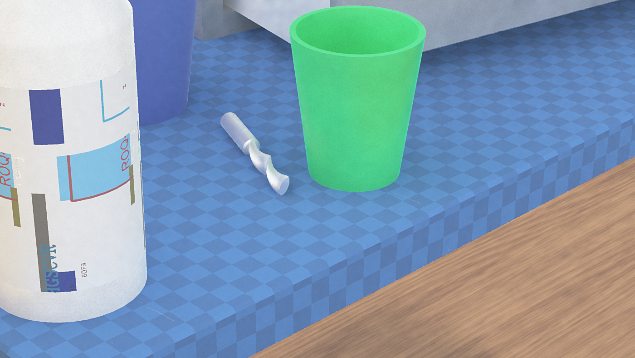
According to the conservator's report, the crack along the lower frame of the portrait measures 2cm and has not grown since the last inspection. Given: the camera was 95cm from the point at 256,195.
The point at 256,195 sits 95cm from the camera.
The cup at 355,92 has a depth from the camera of 91cm.
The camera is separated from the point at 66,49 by 74cm.
